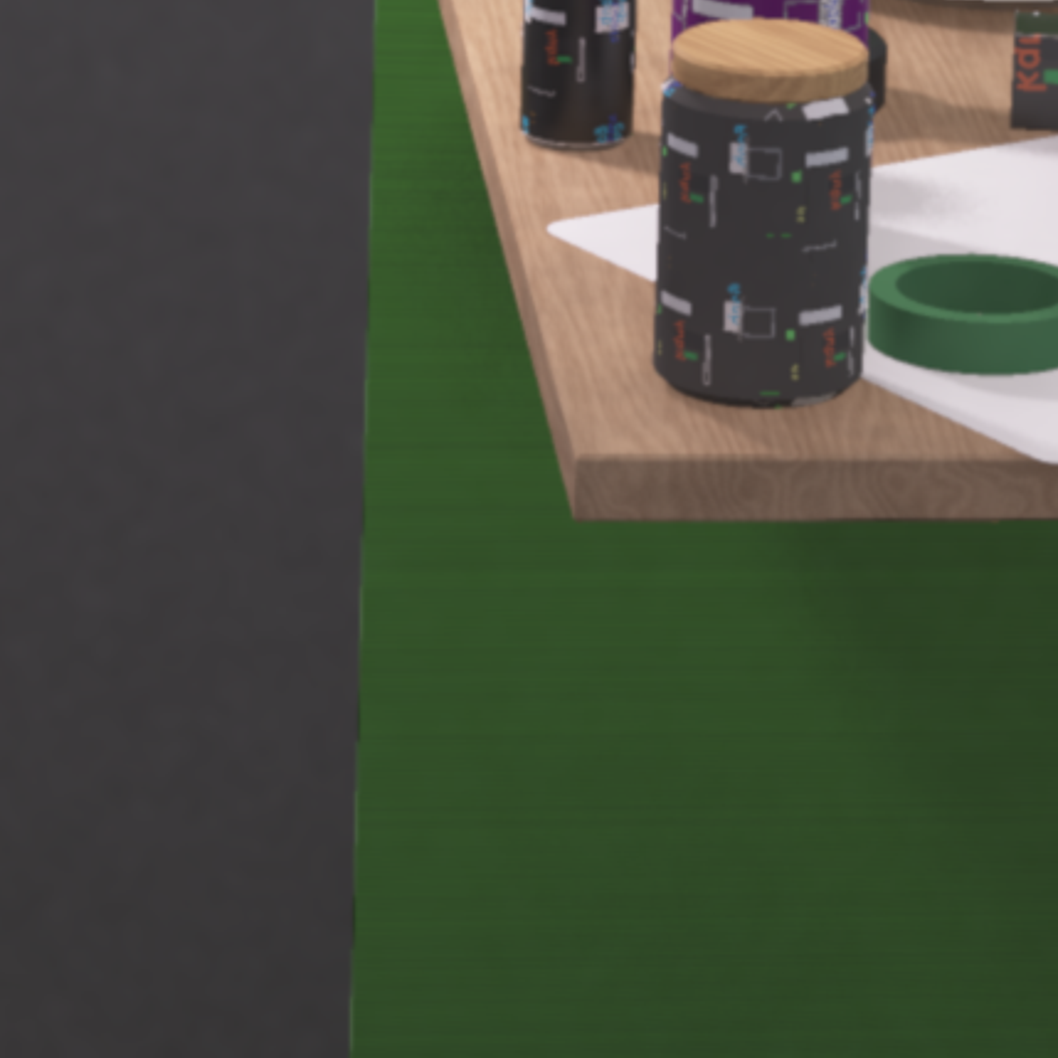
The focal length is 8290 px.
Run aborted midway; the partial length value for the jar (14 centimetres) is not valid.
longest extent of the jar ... 16 centimetres
